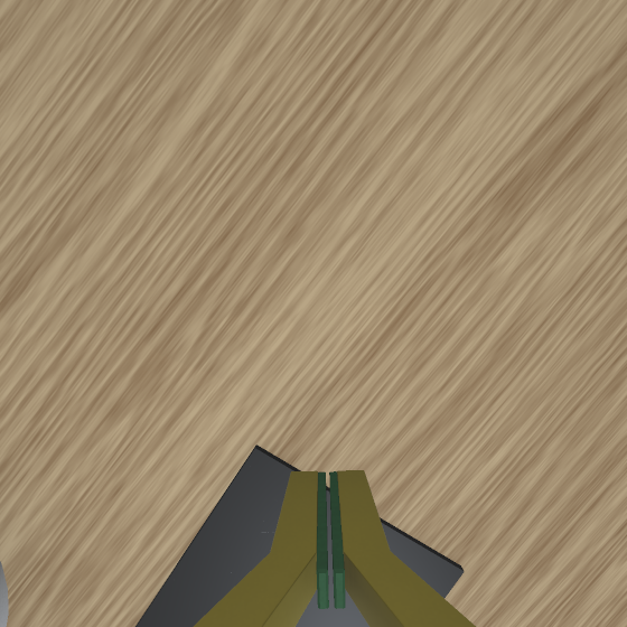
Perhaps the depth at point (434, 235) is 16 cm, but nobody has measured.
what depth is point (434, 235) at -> Approx. 11.9 cm
